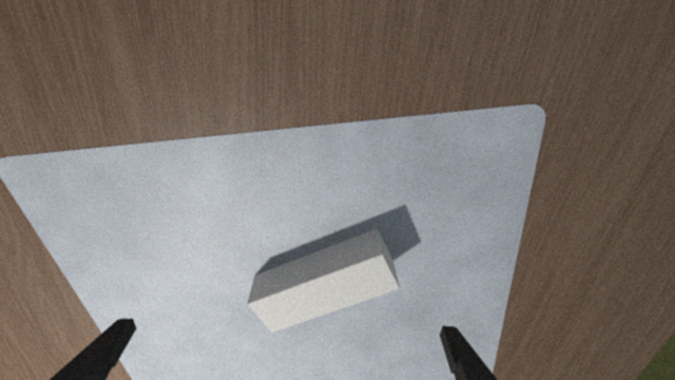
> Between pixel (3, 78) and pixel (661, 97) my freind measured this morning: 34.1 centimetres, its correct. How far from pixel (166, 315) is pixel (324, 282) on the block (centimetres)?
Around 13.4 centimetres
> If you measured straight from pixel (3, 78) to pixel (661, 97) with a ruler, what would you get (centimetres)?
34.1 centimetres
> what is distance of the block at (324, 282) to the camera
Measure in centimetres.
Around 20.8 centimetres
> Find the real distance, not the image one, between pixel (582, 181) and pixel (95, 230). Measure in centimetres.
Around 30.4 centimetres
